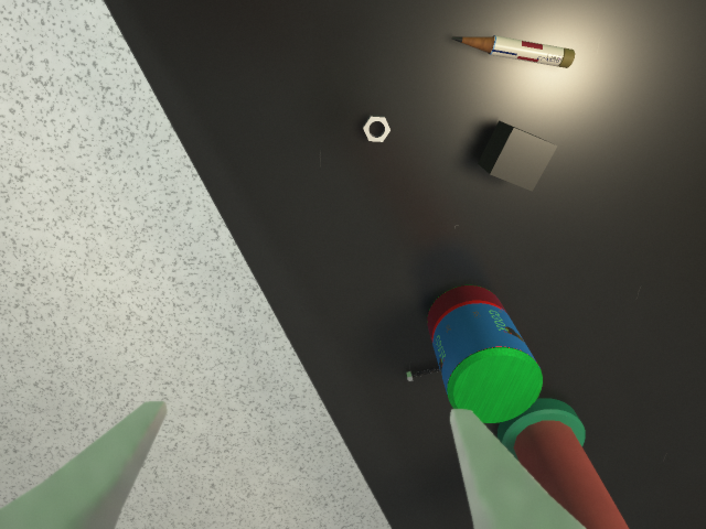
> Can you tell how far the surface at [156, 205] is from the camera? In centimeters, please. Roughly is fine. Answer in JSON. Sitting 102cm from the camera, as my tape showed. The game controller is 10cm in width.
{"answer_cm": 102}
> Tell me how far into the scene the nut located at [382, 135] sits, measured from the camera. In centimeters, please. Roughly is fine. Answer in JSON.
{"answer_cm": 36}
